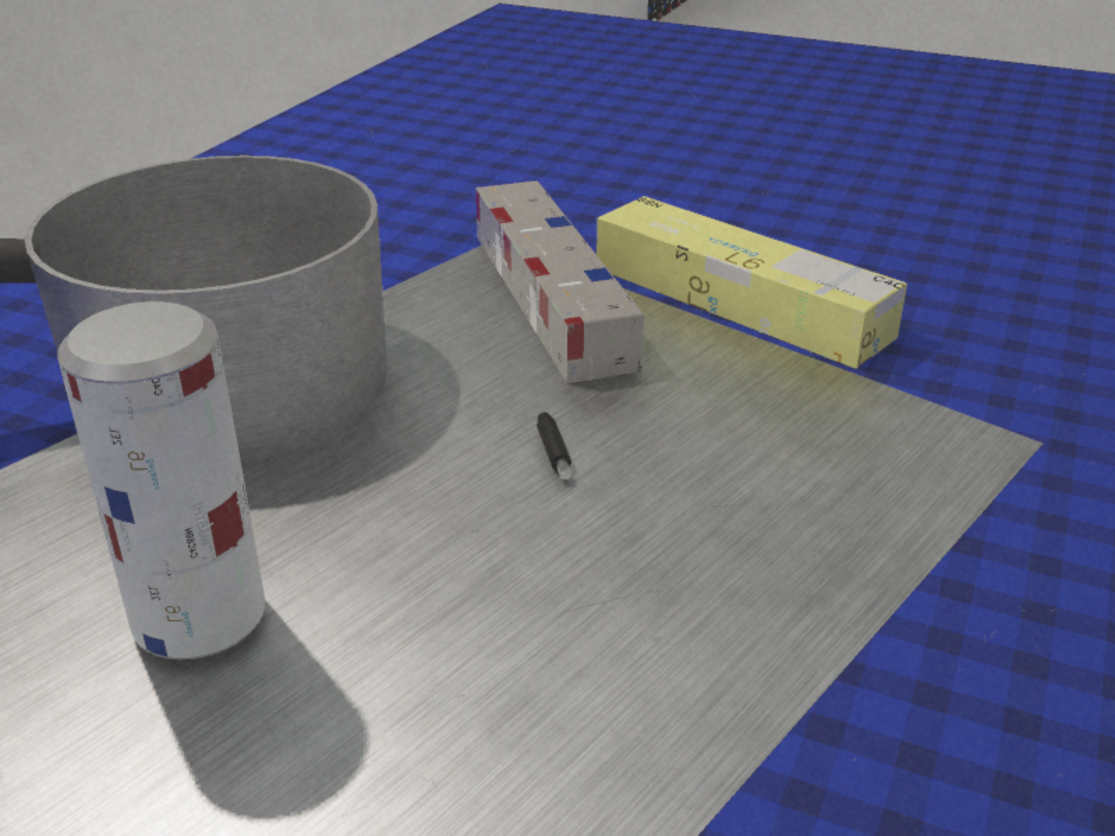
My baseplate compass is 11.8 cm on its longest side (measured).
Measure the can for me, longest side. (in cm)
13.8
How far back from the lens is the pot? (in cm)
67.5
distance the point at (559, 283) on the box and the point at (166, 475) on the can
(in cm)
29.7
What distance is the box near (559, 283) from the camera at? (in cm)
65.1
